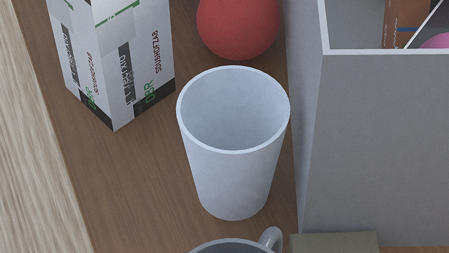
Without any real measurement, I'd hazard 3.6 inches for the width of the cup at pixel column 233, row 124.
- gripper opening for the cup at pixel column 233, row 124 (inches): 3
